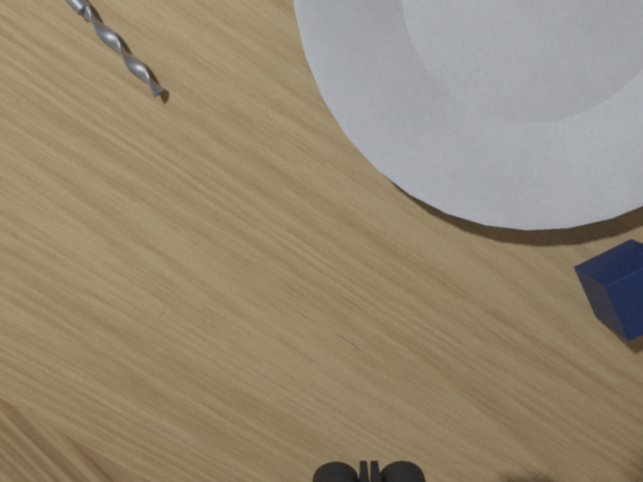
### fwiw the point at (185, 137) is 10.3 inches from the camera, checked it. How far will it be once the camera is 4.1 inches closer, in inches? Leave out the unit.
6.2

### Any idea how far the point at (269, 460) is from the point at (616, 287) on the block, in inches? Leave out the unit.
8.1

